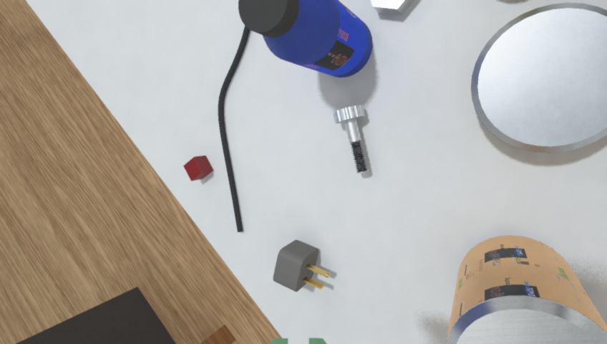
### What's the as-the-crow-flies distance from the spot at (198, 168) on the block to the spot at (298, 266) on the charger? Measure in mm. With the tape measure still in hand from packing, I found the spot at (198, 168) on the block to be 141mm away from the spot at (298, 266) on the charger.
141

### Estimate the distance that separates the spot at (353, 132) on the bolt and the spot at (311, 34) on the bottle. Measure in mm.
98

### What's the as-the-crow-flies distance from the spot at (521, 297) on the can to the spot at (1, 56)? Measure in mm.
2591

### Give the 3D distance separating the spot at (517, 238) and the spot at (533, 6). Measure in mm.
154

